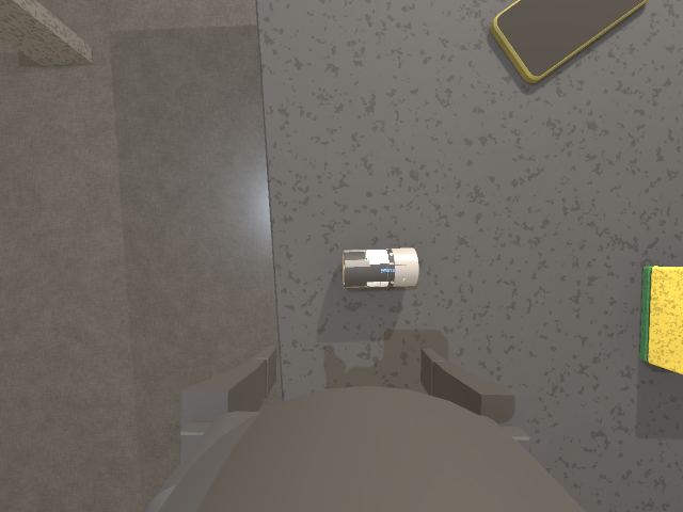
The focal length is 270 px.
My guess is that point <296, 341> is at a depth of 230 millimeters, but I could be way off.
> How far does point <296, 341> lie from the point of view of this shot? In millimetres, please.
251 mm
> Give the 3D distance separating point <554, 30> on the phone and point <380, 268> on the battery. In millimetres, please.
271 mm
